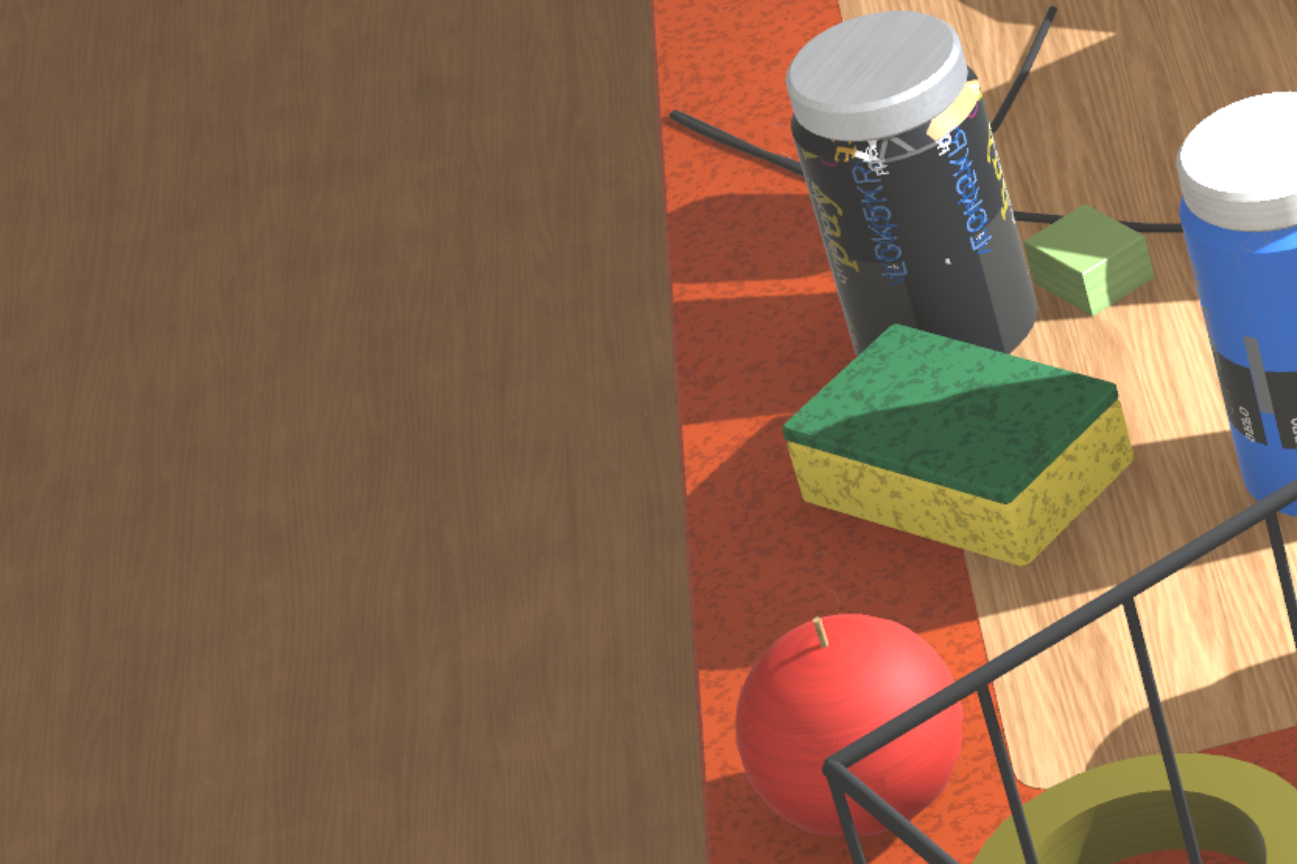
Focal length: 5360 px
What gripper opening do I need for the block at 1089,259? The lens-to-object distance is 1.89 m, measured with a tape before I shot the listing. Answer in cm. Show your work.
Depth = 189.0 cm (as stated)
Endpoints: (1045, 287), (1134, 231)
Size in pixels = √((1134 - 1045)² + (287 - 231)²) = 105 px
Real size = depth · size in pixels / focal length = 189.0 · 105 / 5360 = 3.7 cm
